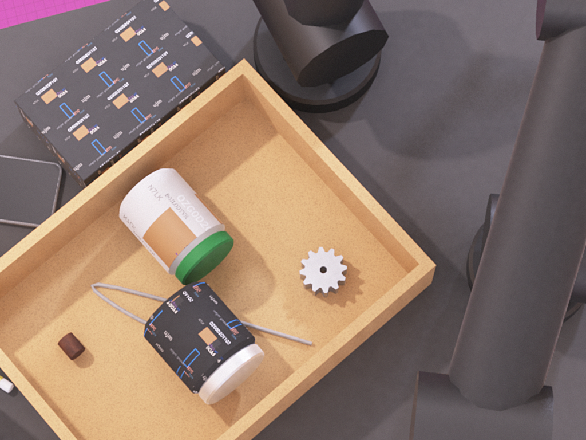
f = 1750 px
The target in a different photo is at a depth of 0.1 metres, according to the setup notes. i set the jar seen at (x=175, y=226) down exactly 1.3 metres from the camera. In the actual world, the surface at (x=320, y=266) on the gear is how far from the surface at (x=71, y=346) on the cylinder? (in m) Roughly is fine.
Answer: Approximately 0.2 metres
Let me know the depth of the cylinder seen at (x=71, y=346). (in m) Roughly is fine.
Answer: Approximately 1.3 metres
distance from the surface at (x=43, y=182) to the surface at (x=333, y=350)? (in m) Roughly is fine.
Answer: Approximately 0.3 metres
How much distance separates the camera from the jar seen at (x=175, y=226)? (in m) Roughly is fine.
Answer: 1.3 metres
